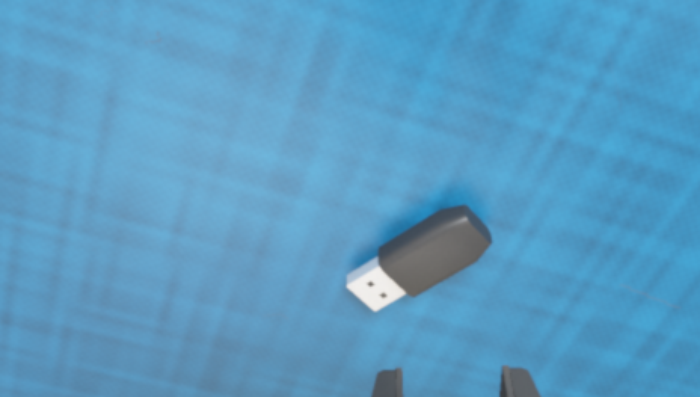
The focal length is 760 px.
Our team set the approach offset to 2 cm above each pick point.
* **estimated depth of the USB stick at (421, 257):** 19 cm.
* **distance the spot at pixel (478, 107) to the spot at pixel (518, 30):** 2 cm.
